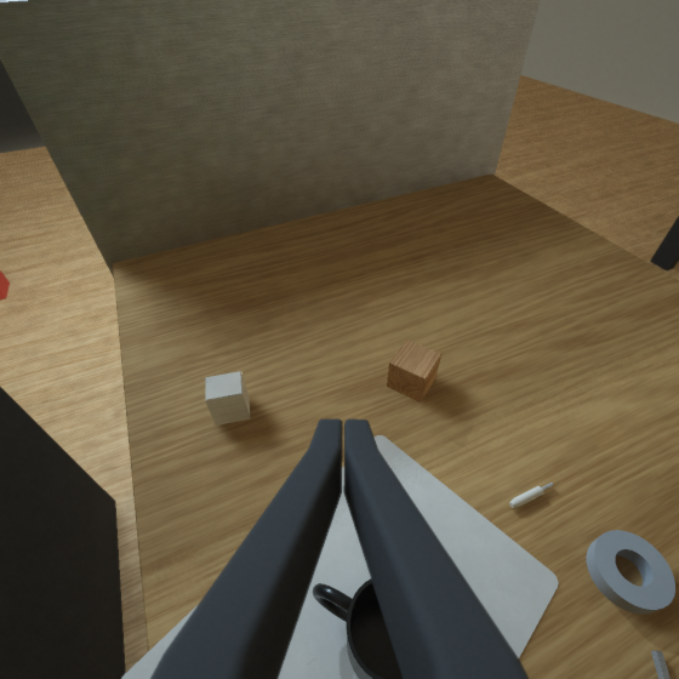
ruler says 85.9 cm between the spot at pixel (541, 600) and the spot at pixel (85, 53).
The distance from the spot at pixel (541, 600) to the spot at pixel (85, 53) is 85.9 cm.
